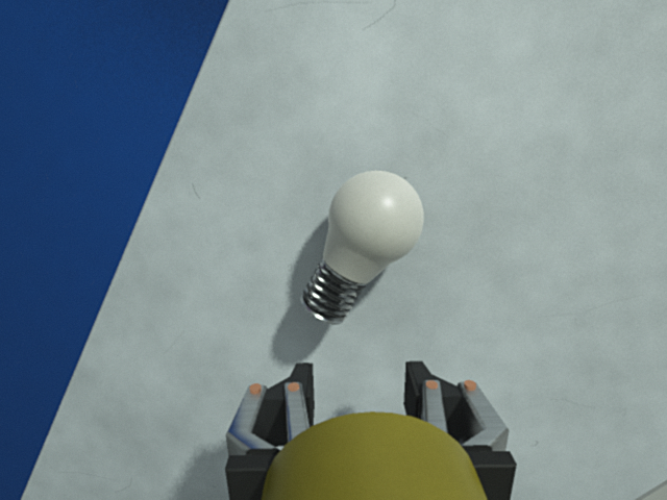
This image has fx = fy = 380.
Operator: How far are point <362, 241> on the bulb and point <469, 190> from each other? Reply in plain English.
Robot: In the real scene, point <362, 241> on the bulb and point <469, 190> are separated by 2.6 inches, point to point.
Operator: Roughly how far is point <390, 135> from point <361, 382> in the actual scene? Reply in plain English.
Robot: The segment joining point <390, 135> and point <361, 382> has a length of 5.5 inches.
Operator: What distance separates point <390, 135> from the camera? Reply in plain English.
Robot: The depth of point <390, 135> is 7.3 inches.
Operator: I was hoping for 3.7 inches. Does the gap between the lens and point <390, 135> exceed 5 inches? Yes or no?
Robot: Yes
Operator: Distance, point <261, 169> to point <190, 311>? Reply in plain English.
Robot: A straight line from point <261, 169> to point <190, 311> would be 3.9 inches long.
